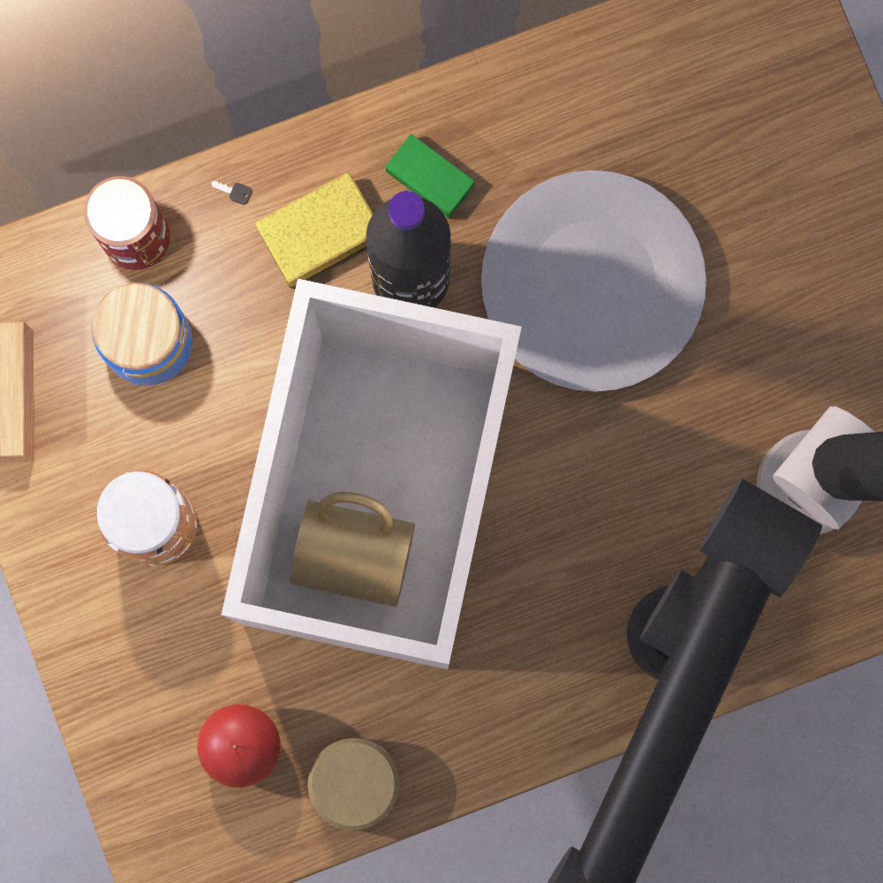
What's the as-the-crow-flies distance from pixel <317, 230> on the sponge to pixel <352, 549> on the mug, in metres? About 0.3 m.
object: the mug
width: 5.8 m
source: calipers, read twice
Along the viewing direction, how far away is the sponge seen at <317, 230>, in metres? About 2.2 m.
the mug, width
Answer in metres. 5.8 m can't be right. It looks like about 0.1 m.
